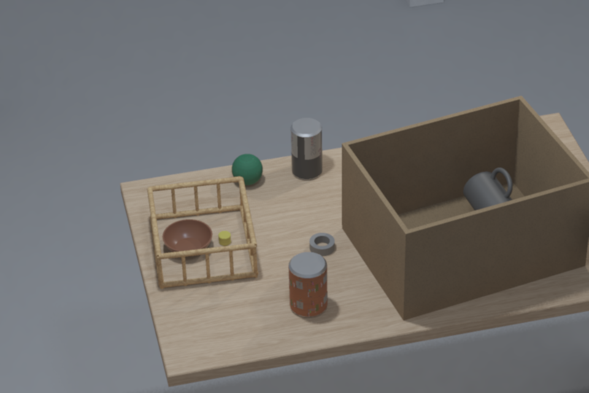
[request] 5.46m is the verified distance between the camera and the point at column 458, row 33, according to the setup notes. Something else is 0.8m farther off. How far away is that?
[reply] Going by the figure you gave, it's 6.26m.
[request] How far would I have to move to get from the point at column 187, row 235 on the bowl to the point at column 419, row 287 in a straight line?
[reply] From the point at column 187, row 235 on the bowl to the point at column 419, row 287 it is 0.52m.
